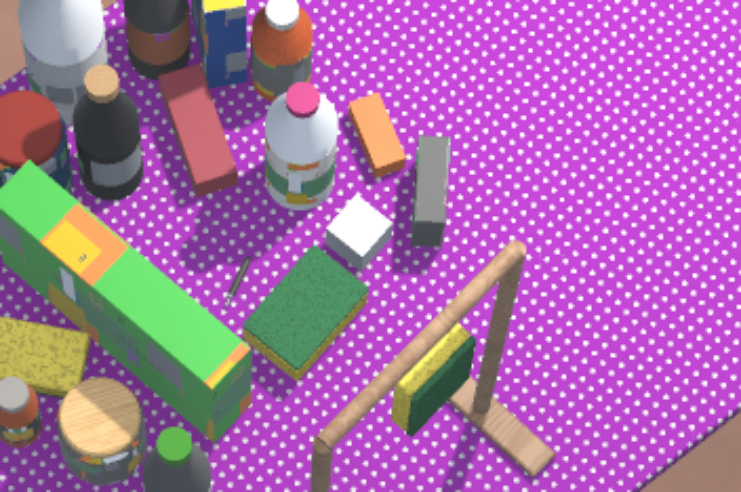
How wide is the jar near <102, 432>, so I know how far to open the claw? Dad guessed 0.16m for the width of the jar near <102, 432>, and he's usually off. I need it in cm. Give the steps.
Distance: about 307.8 cm
Endpoints: (59, 438), (144, 424)
Apparent span = sqrt((144 - 59)^2 + (438 - 424)^2) = 86 px
Focal length: about 3450 px
Physical span = distance * apparent span / focal length = 307.8 * 86 / 3450 = 7.7 cm
